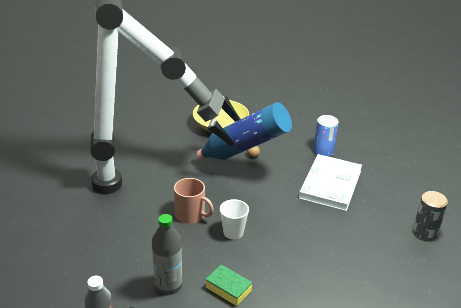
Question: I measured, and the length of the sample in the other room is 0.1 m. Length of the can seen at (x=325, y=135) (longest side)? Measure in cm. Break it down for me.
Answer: Distance ≈ 185.4 cm
Opposite edges: (322, 155), (328, 115)
Span in the image = √((328 − 322)² + (155 − 115)²) = 40 px
Focal length ≈ 590 px
True span = distance × span in the image ÷ focal length = 185.4 × 40 ÷ 590 = 12.6 cm
